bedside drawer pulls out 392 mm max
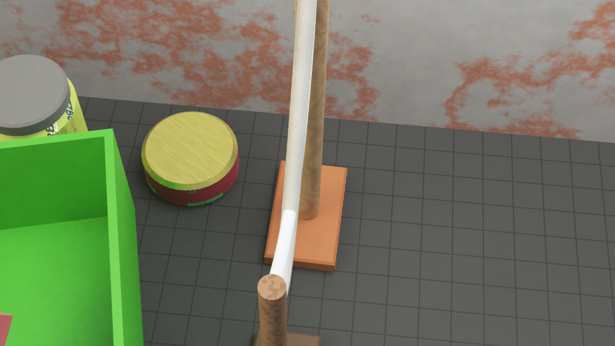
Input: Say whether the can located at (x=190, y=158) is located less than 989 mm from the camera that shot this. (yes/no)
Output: yes
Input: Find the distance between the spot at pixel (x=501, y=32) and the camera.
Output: The depth of the spot at pixel (x=501, y=32) is 1171 mm.
